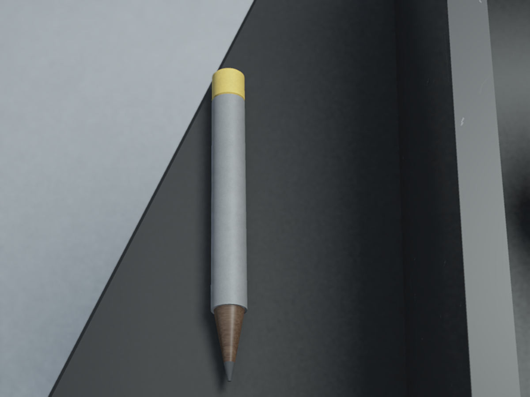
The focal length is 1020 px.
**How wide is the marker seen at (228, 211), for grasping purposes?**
1.5 cm.

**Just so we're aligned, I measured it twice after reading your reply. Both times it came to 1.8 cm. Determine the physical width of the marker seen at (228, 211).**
1.8 cm.

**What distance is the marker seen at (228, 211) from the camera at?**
52.4 cm.

